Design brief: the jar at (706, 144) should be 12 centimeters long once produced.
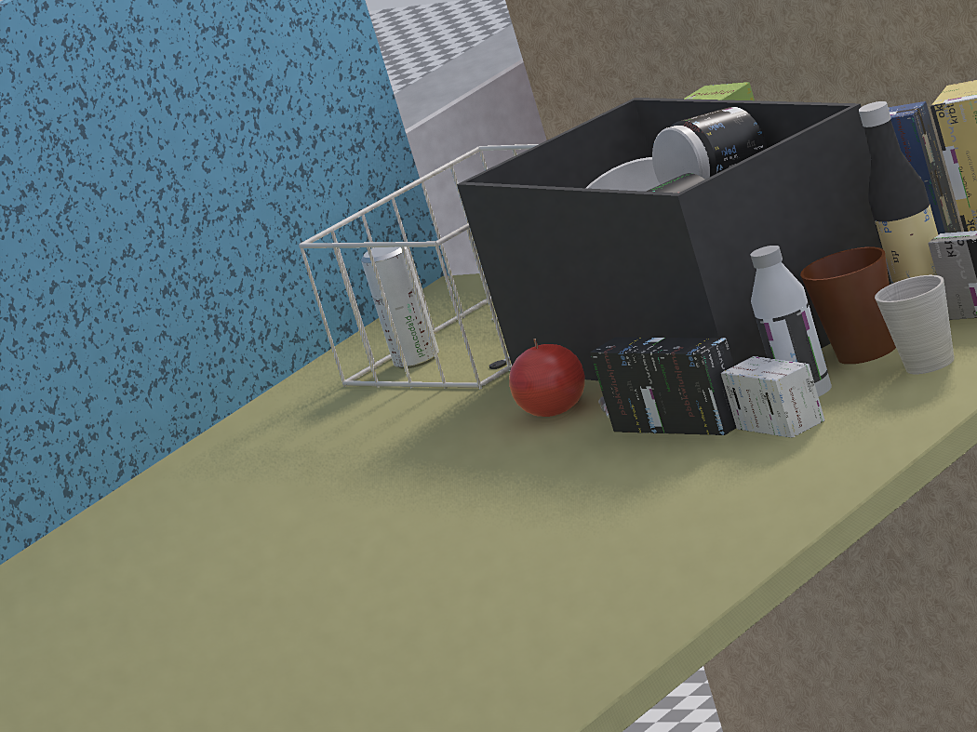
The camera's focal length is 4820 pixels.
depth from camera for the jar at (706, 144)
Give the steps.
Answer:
True size ≈ 12.1 cm
Opposite edges: (652, 161), (762, 130)
Apparent size = √((762 - 652)² + (161 - 130)²) = 114 px
Depth = focal length · true size / apparent size = 4820 · 12.1 / 114 = 511.6 cm
